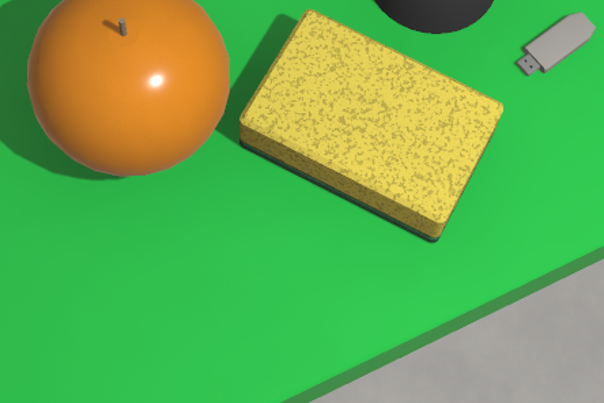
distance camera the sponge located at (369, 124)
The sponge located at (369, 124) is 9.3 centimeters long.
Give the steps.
Real size ≈ 9.3 cm (from the question)
Endpoints: (267, 72), (471, 175)
Size in the image = √((471 - 267)² + (175 - 72)²) = 229 px
Focal length ≈ 1410 px
Depth = focal length · real size / size in the image = 1410 · 9.3 / 229 = 57.3 cm
